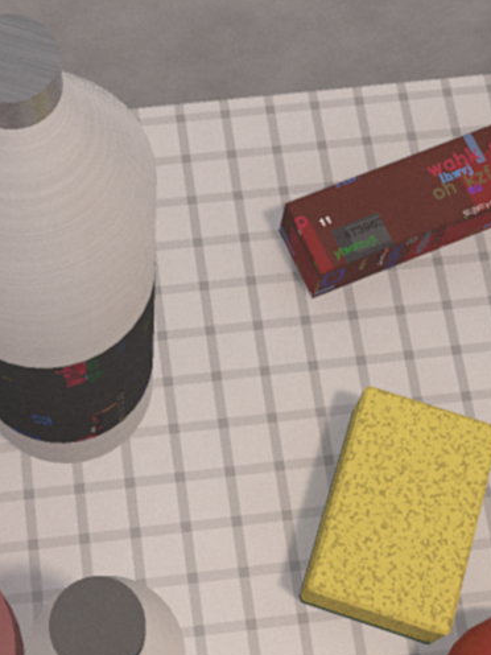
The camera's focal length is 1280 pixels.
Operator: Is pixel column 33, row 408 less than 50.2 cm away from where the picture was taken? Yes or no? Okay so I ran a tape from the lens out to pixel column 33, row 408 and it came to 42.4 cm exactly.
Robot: Yes.
